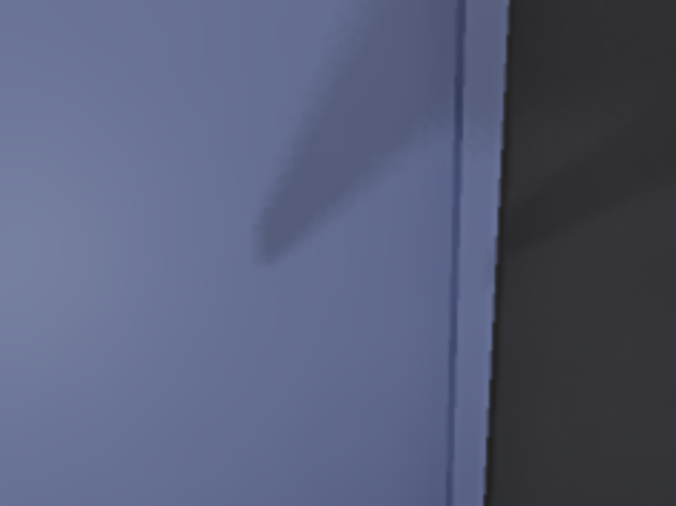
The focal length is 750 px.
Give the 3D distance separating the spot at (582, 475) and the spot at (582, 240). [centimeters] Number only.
6.7
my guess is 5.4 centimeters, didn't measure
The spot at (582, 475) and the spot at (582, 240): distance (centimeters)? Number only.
6.7
